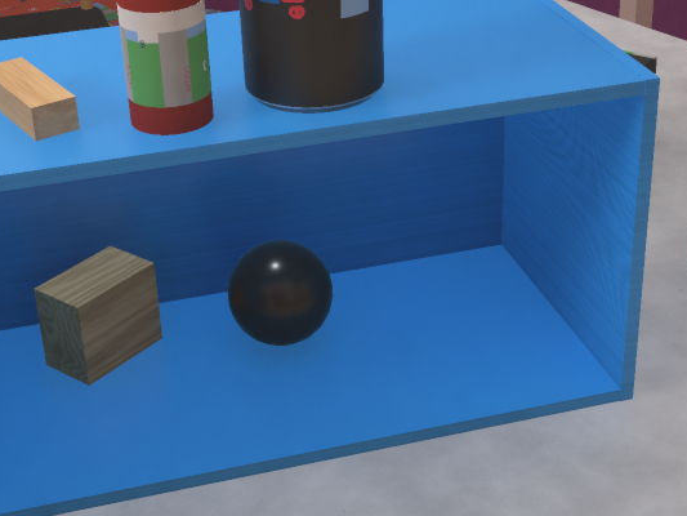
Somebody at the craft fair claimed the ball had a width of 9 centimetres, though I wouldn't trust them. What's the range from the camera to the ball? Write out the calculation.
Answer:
Physical span ≈ 6.4 cm
Edges: (228, 292), (331, 292)
Span in pixels = 331 - 228 = 103 px
Focal length ≈ 1310 px
Depth = focal length × physical span / span in pixels = 1310 × 6.4 / 103 = 81.4 cm
